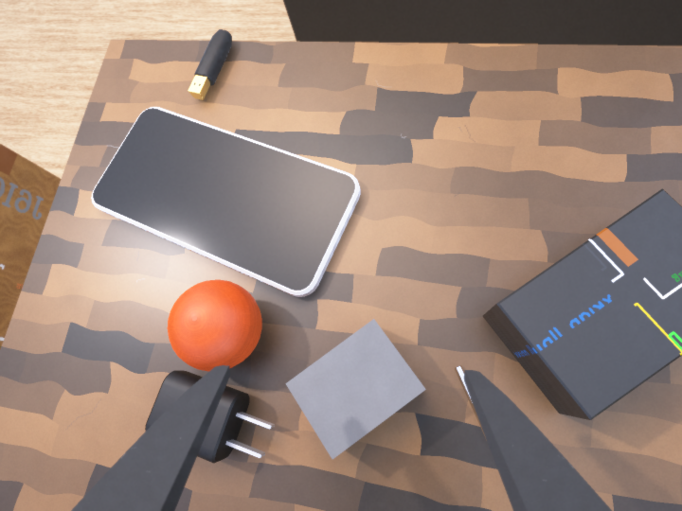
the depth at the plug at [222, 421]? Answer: 18.7 cm
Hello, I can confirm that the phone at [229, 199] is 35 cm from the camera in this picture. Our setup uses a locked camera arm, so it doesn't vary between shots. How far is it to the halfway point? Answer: 17.5 cm
